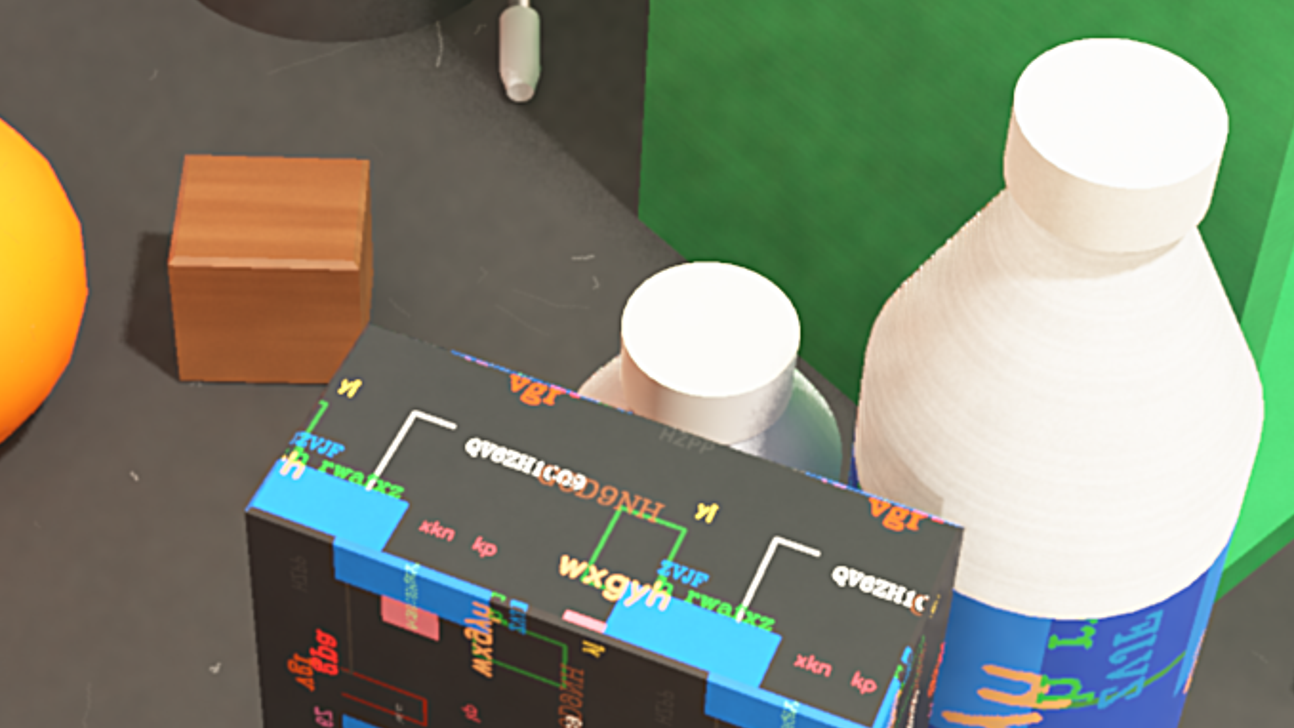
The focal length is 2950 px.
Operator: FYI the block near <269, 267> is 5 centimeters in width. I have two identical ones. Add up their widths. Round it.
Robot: Going by the figure you gave, it's 10 centimeters.
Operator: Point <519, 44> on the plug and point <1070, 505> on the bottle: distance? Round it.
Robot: I get 34 centimeters.
